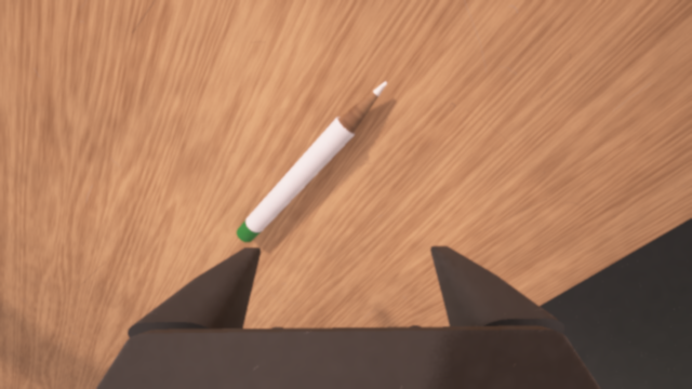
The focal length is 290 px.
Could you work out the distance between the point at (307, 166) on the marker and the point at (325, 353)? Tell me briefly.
0.119 meters or so.
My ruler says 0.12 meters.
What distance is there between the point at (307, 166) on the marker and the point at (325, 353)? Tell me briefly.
I'll go with the given 0.12 meters.
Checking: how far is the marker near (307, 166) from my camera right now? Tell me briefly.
It's 0.17 meters away.
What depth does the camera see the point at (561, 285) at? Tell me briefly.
Depth: 0.244 meters.
